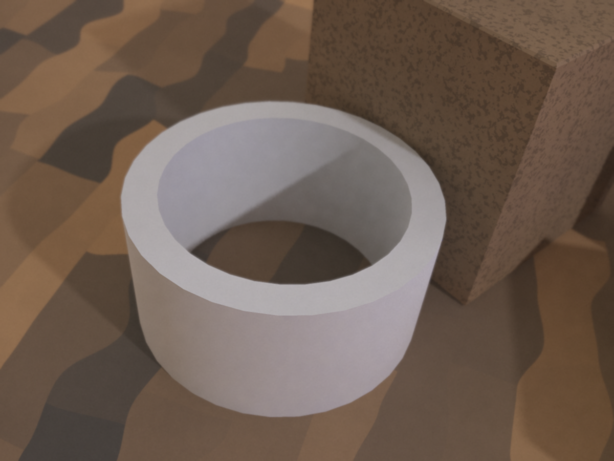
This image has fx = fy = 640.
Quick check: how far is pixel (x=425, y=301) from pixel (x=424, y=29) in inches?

3.7 in.

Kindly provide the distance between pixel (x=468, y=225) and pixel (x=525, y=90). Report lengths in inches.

2.1 in.

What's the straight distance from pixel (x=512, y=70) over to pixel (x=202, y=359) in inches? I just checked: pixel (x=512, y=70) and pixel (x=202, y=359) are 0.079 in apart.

About 4.6 in, going by the photo. Is 0.079 in a typo?

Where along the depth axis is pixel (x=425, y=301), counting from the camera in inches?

9 in.

